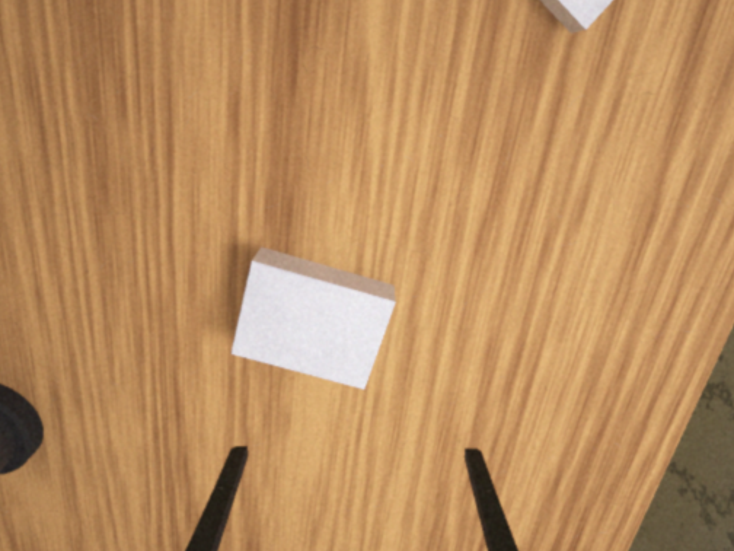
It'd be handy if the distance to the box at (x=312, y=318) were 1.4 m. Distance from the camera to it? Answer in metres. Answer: 0.349 m
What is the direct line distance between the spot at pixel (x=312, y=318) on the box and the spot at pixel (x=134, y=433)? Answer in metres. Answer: 0.218 m
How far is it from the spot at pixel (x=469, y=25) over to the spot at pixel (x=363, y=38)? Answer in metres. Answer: 0.068 m
